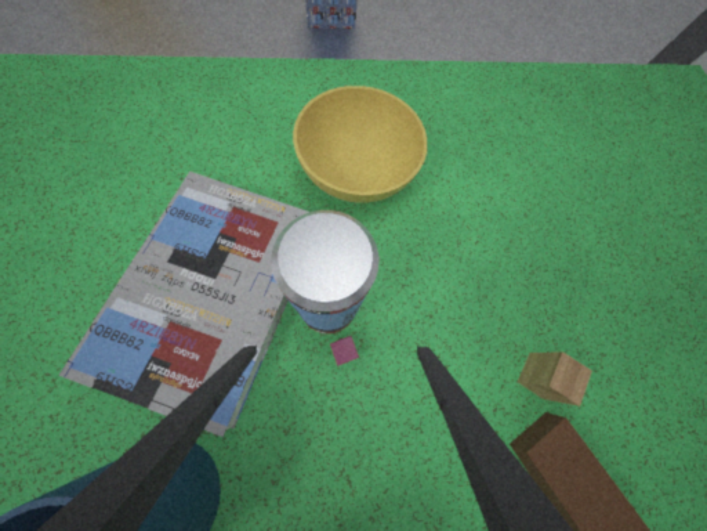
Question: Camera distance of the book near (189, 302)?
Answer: 22.9 centimetres

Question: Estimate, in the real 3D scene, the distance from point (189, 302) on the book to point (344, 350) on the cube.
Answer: 13.3 centimetres

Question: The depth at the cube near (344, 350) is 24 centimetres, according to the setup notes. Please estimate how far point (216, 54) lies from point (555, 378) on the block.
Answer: 185 centimetres

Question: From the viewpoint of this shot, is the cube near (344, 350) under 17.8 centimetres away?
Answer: No

